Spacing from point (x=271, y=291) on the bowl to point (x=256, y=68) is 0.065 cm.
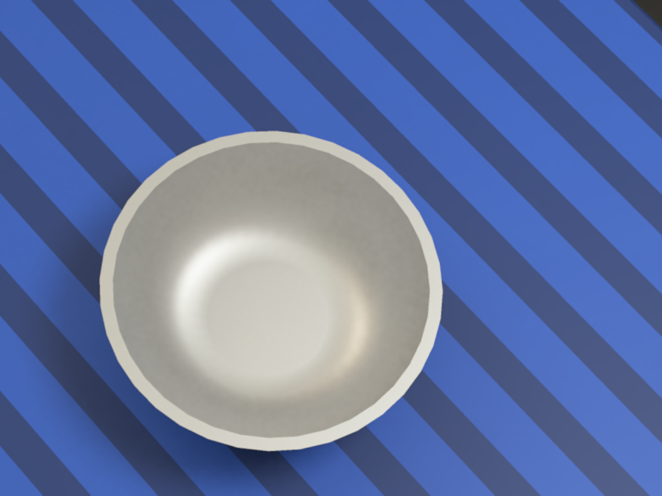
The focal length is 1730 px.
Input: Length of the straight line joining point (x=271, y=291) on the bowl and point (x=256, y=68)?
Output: About 0.065 m, going by the photo. Is 0.065 cm a typo?
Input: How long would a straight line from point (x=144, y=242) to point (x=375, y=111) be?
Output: About 0.076 m.
